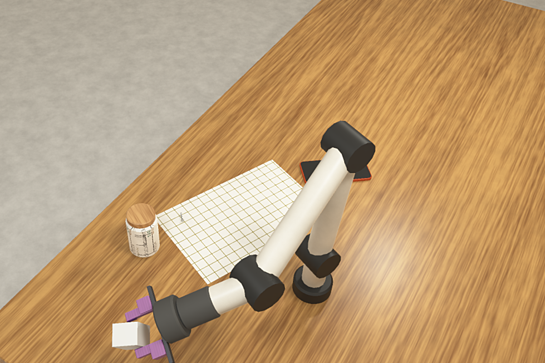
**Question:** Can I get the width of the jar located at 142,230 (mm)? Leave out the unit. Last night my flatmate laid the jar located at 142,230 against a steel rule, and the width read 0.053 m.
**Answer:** 53

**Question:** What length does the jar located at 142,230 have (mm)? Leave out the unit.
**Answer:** 100

